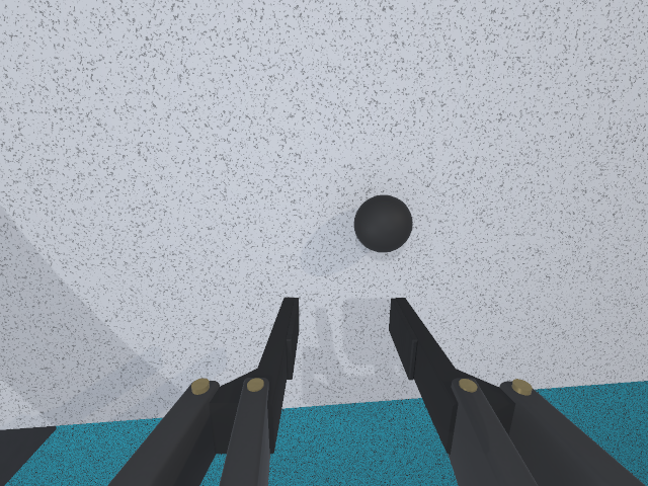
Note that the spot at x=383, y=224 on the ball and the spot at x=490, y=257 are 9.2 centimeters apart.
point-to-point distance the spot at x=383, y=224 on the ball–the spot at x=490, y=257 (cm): 9.2
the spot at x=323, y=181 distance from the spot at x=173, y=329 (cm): 13.6
